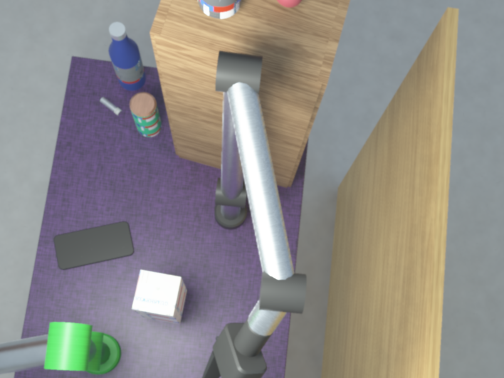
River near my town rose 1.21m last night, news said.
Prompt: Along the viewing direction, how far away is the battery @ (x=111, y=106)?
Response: around 1.56m

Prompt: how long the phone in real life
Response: around 0.15m

